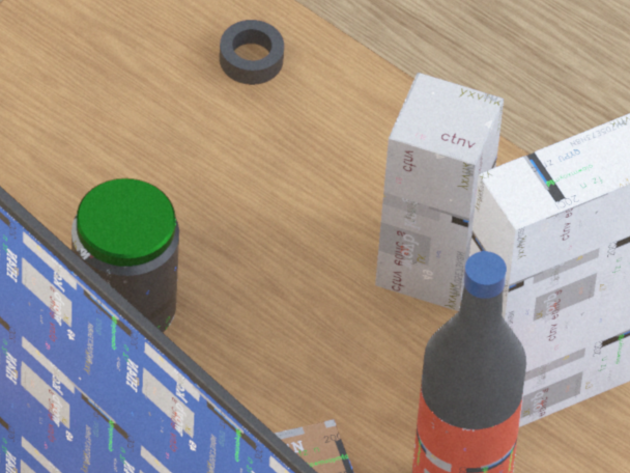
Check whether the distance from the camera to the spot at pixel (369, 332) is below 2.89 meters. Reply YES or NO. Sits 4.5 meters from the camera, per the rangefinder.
NO.
